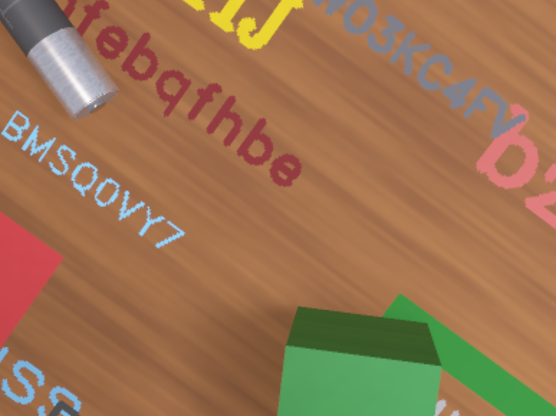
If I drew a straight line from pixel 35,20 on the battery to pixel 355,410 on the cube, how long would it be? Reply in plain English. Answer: The 3D distance between pixel 35,20 on the battery and pixel 355,410 on the cube comes to 157 mm.
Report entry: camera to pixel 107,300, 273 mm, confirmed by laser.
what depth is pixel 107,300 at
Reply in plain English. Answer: Pixel 107,300 is at a depth of 273 mm.
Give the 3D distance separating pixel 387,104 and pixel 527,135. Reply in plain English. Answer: Measured point to point, pixel 387,104 and pixel 527,135 are 49 mm apart.
